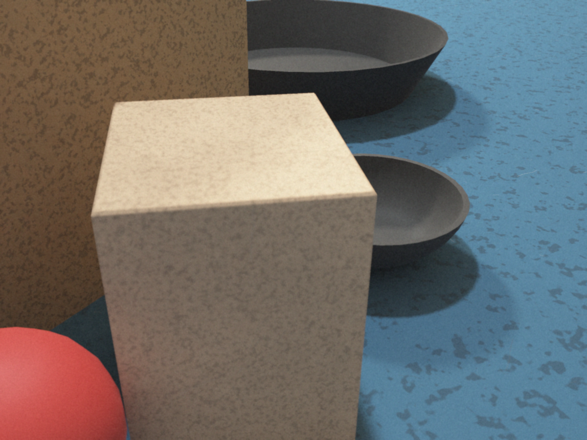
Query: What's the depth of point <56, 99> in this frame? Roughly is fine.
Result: 23cm
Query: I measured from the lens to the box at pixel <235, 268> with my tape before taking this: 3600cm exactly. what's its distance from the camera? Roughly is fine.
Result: About 17cm, going by the photo. Is 3600cm a typo?
